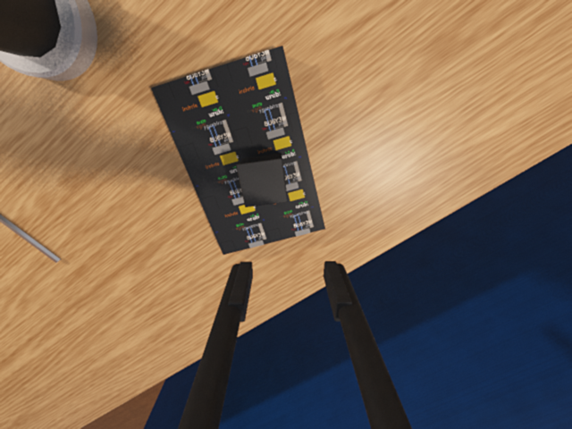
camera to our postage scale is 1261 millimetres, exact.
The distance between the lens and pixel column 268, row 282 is 302 millimetres.
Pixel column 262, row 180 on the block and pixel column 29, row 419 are 591 millimetres apart.
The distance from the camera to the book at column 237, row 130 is 218 millimetres.
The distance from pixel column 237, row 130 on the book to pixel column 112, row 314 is 301 millimetres.
